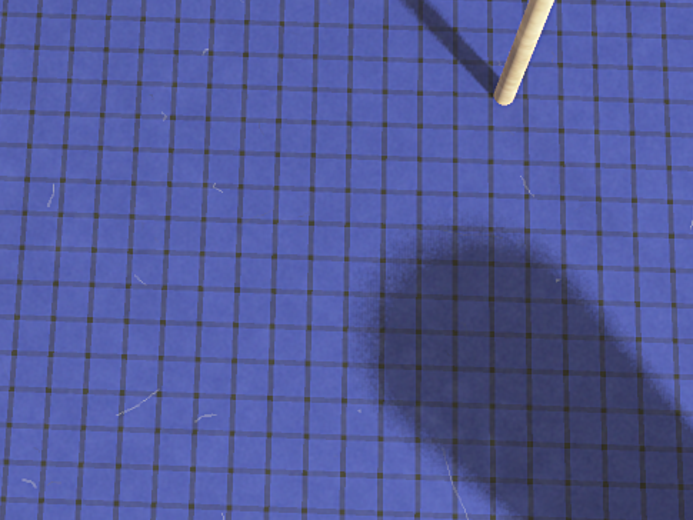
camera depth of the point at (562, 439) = 30.6 in
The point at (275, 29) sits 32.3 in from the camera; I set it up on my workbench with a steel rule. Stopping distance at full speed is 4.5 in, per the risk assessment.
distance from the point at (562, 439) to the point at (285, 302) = 5.2 in
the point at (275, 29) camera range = 32.3 in
